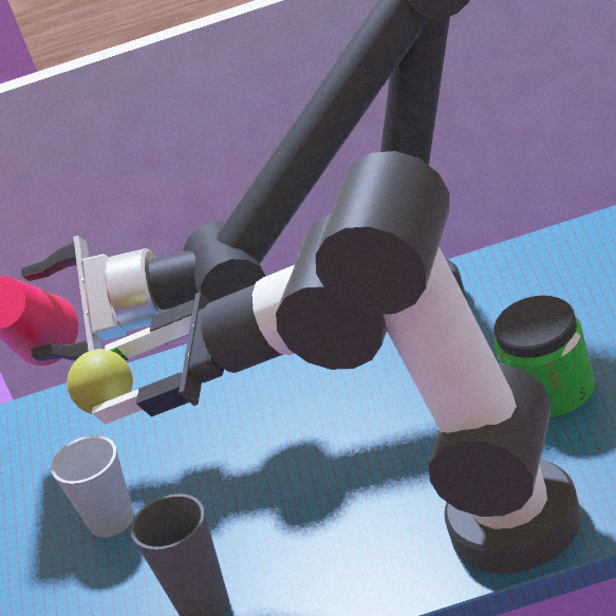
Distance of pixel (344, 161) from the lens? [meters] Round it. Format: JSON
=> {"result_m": 2.6}
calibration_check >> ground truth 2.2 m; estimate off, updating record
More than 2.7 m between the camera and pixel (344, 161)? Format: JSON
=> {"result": false}
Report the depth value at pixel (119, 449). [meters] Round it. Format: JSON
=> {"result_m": 1.9}
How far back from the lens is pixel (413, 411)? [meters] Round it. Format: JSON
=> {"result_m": 1.8}
